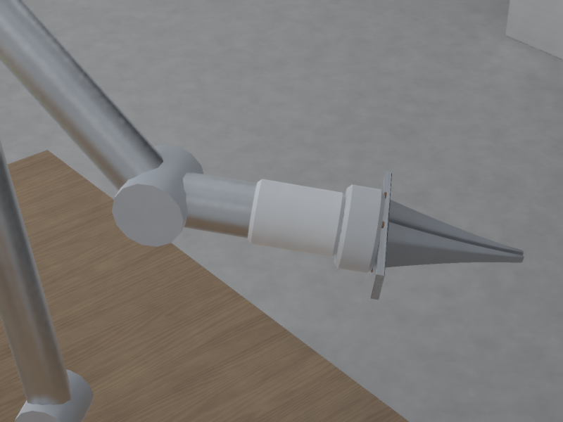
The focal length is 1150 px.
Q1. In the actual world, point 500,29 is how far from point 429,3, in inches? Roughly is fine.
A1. 11 inches

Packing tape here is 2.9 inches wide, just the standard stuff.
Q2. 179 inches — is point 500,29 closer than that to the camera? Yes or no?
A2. yes

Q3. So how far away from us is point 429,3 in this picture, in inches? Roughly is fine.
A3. 151 inches

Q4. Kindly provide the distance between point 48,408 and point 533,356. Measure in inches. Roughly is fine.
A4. 59 inches

